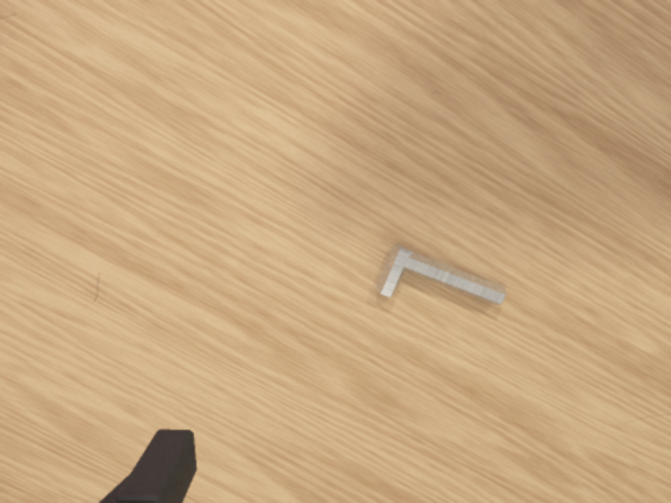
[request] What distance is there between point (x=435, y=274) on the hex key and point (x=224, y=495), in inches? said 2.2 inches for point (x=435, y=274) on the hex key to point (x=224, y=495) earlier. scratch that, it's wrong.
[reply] 5.8
